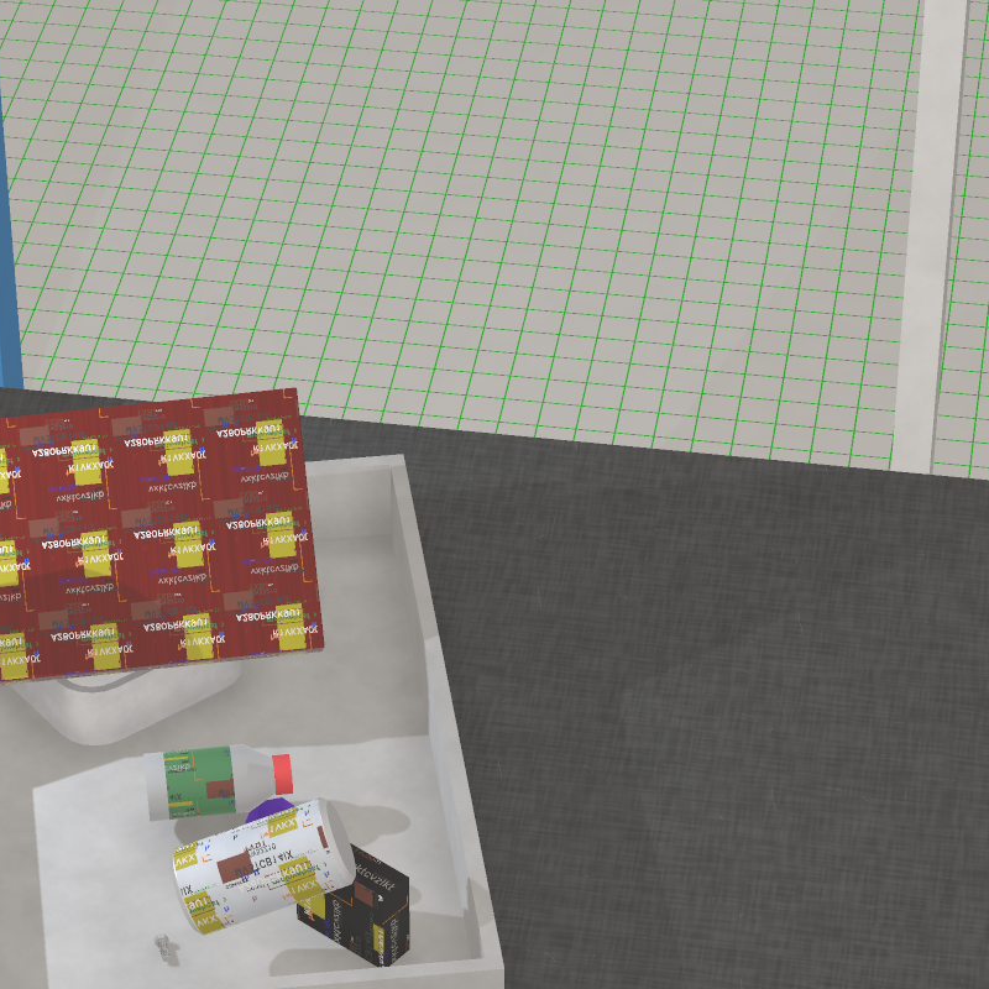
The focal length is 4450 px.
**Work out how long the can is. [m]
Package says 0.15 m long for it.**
0.15 m.

